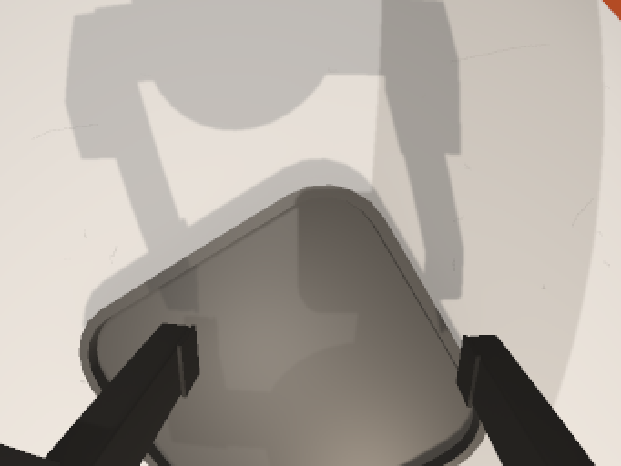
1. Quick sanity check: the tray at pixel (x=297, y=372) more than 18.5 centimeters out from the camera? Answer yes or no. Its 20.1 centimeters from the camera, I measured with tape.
Yes.
